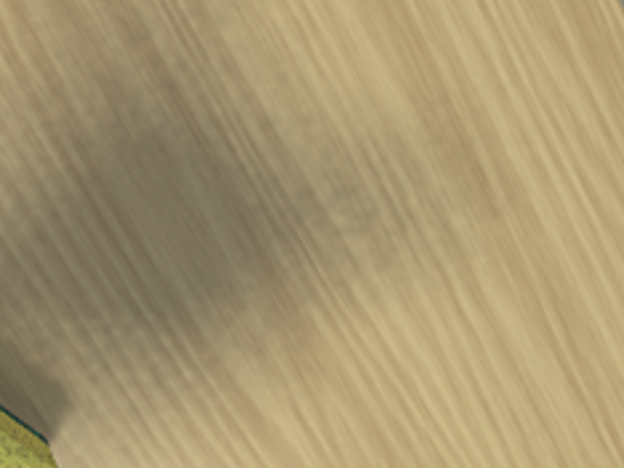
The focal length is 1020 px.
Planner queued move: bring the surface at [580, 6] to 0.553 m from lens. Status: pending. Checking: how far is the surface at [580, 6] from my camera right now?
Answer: 0.256 m
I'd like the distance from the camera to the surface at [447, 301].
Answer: 0.248 m
